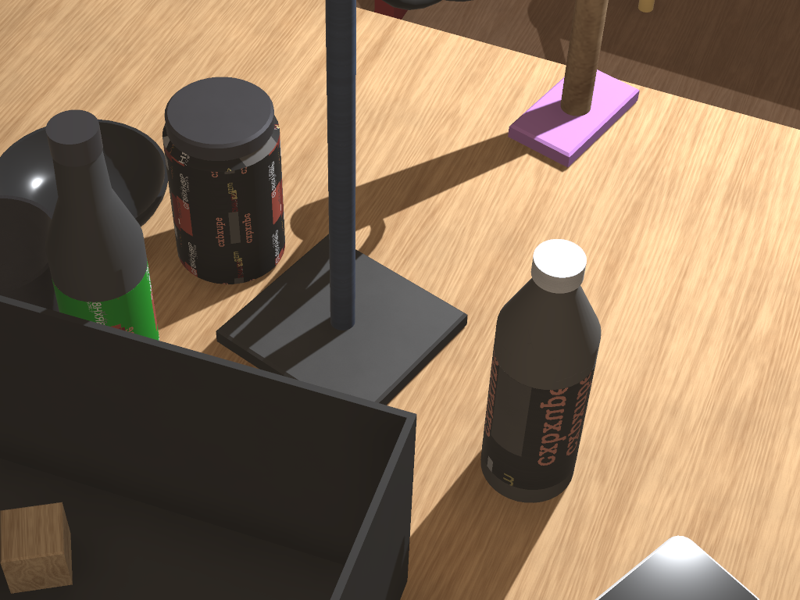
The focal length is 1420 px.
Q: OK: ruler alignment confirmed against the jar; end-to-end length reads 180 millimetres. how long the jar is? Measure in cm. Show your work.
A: True size ≈ 18.0 cm (given)
Answer: 18.0 cm
